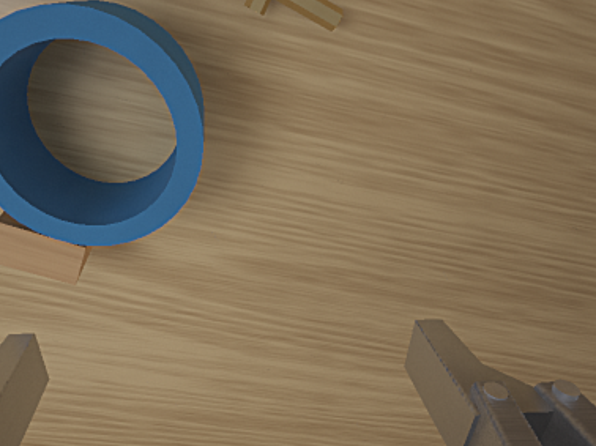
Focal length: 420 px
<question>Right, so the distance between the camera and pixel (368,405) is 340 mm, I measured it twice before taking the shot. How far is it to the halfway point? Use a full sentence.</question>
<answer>That would be 170 mm.</answer>
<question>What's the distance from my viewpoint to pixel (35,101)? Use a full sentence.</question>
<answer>The distance from the camera to pixel (35,101) is 188 mm.</answer>
